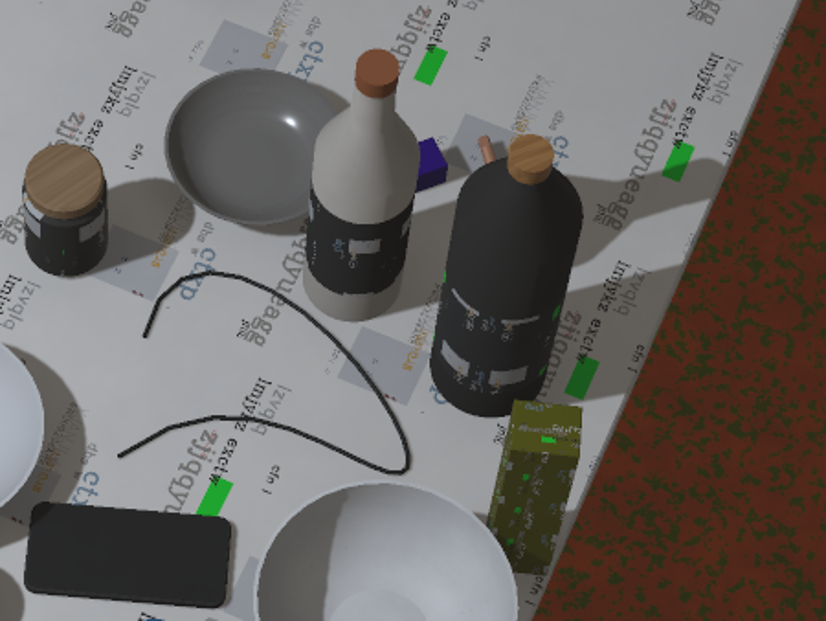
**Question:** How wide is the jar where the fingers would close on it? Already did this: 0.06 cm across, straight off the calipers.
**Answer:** Roughly 0.06 m. The 0.06 cm figure must have the wrong number or unit.

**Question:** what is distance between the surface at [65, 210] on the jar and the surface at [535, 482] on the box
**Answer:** Around 0.41 m, point to point.

